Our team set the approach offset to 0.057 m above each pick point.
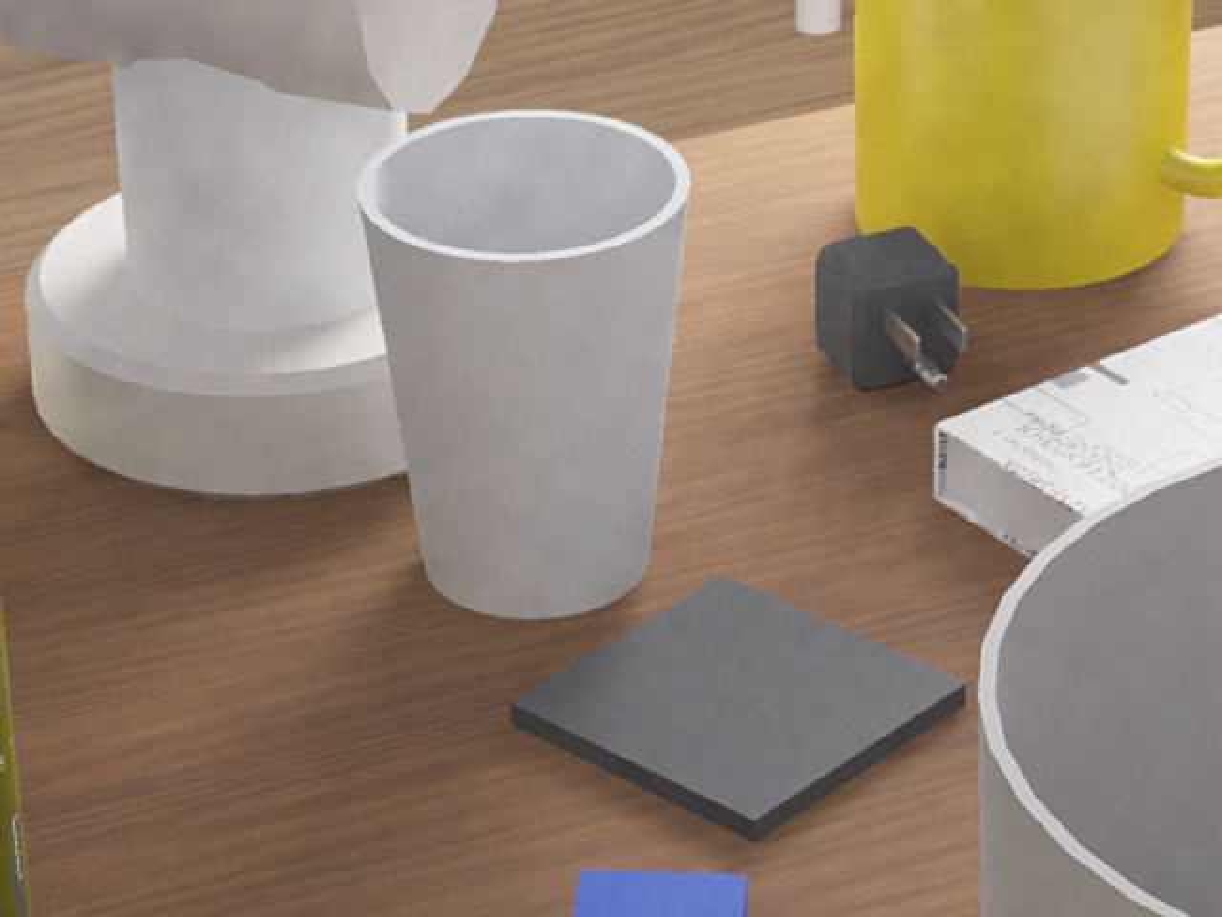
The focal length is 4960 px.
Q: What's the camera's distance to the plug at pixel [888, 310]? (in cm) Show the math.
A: Actual size ≈ 3.6 cm
Endpoints: (816, 309), (957, 309)
Size in pixels = 957 − 816 = 141 px
Depth = focal length × actual size ÷ size in pixels = 4960 × 3.6 ÷ 141 = 126.6 cm
